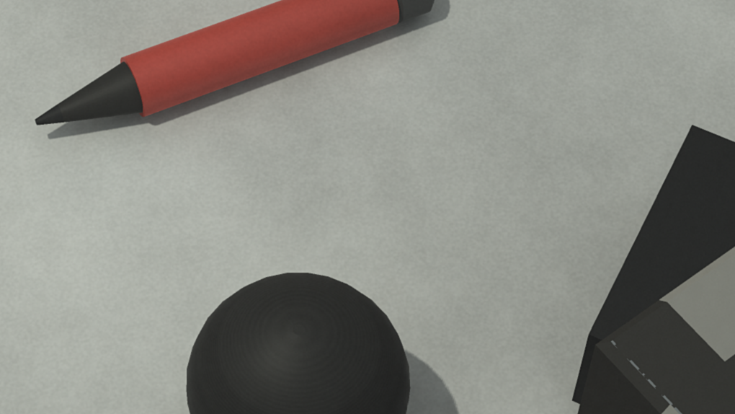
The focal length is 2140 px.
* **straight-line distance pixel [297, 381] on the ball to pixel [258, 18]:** 99 millimeters
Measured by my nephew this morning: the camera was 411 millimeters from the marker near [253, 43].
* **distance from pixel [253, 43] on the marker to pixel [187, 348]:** 62 millimeters
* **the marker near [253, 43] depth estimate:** 411 millimeters
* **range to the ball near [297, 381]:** 344 millimeters
